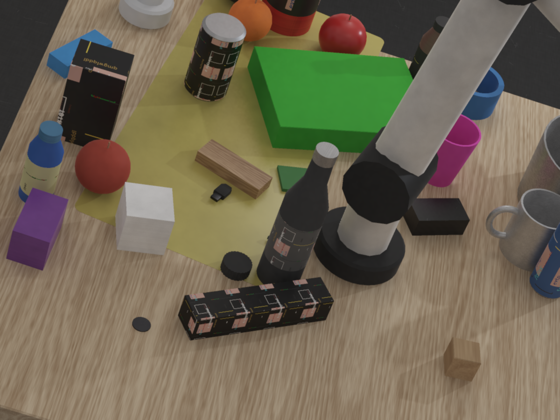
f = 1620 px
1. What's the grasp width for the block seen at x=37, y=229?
6 centimeters
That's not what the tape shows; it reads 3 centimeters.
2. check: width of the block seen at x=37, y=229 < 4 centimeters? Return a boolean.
True
